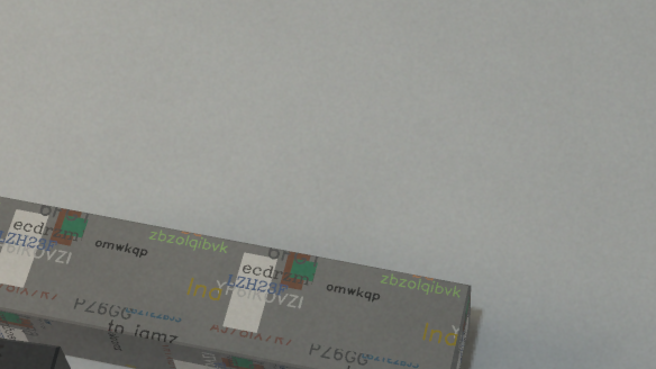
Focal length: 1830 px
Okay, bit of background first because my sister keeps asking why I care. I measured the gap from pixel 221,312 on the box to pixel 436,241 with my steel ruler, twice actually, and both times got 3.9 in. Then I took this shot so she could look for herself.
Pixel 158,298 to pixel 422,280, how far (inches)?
roughly 3.9 in

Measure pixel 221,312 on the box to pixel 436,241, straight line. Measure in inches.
3.9 in

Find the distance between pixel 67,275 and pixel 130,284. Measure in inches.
roughly 1 in

